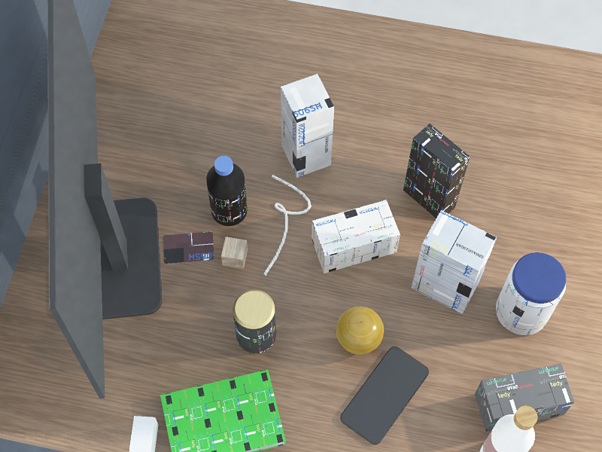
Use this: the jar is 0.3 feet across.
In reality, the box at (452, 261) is 0.4 feet wide.
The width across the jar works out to 0.3 feet.
